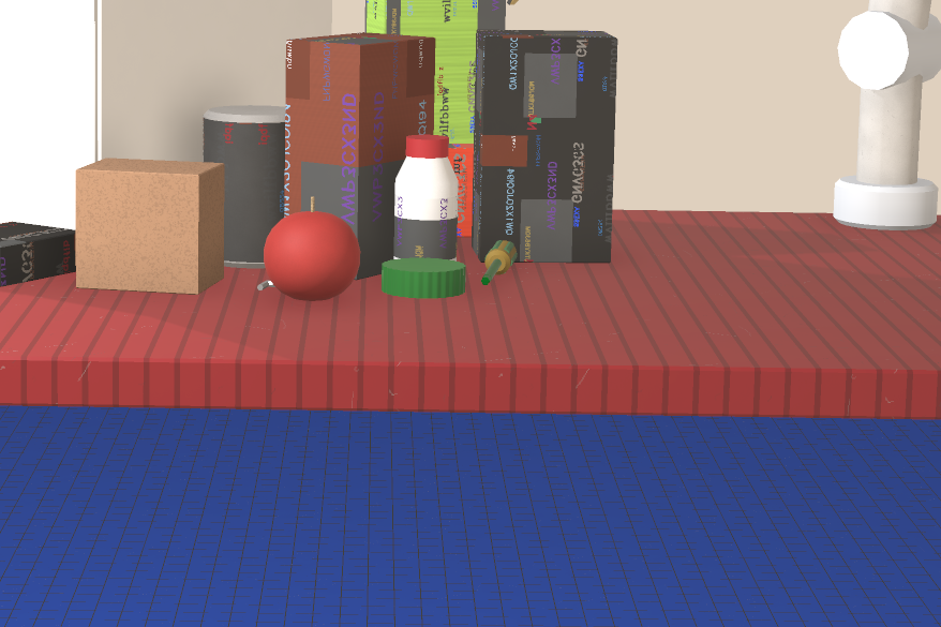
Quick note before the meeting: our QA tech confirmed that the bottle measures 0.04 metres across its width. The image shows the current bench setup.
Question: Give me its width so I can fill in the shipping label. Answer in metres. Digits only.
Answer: 0.04

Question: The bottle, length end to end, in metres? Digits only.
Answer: 0.08

